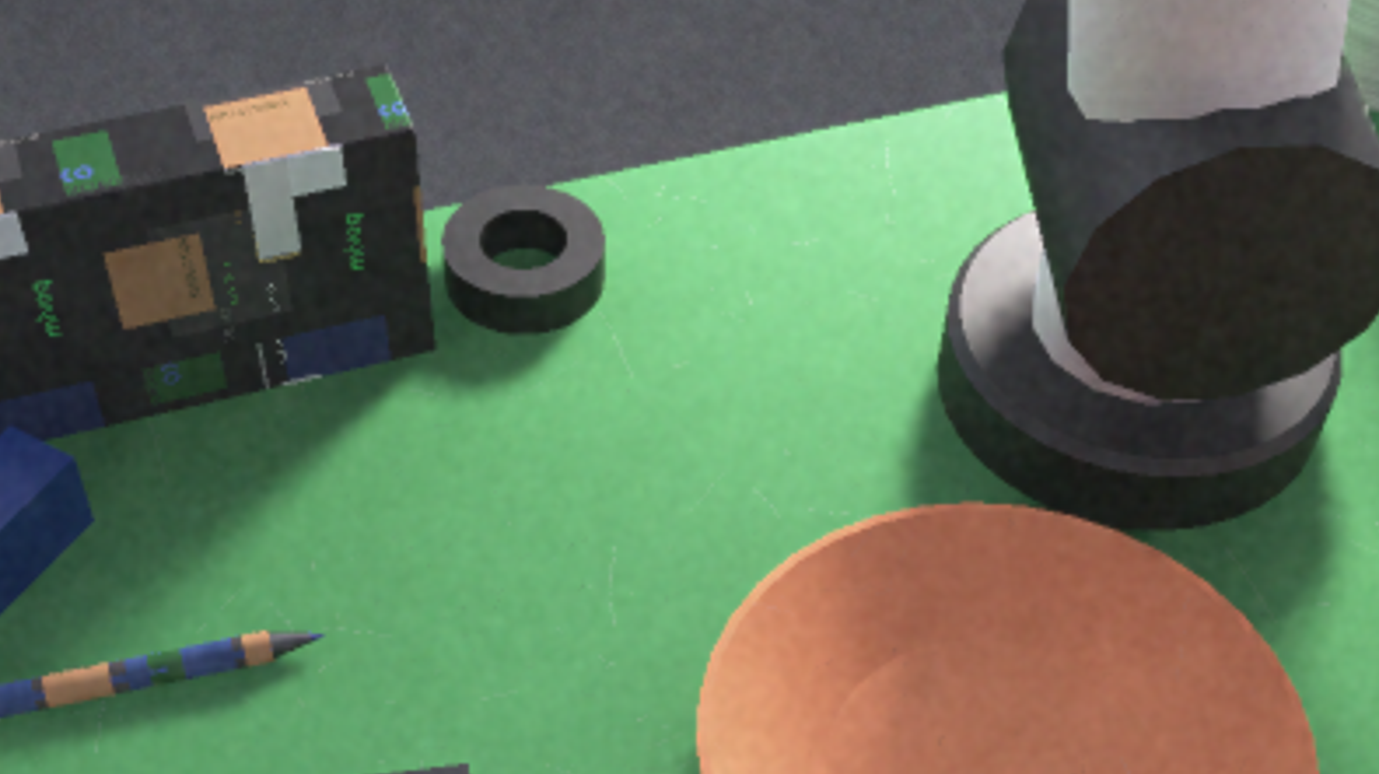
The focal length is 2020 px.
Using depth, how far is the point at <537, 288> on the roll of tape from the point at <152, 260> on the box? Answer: 13.8 cm
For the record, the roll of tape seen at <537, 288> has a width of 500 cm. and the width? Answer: Roughly 5.6 cm. The 500 cm figure must have the wrong number or unit.
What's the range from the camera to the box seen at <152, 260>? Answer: 64.9 cm
